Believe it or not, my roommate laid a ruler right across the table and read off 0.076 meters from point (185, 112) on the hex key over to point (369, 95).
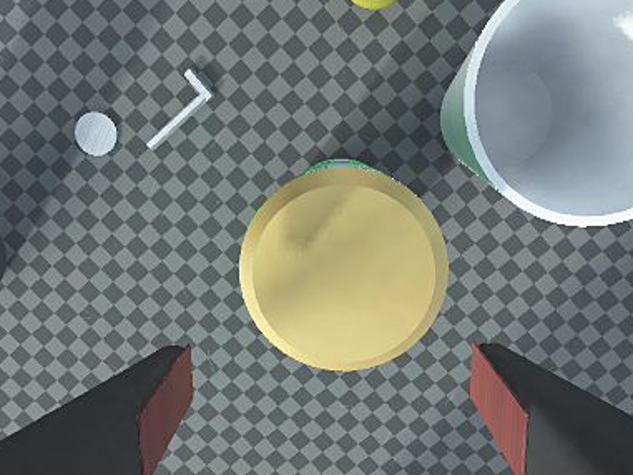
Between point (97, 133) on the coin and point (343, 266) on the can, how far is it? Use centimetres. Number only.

15.6

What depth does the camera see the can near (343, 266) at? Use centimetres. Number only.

11.1

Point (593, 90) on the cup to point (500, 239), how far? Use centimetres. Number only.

6.9

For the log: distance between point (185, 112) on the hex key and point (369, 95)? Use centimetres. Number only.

7.6

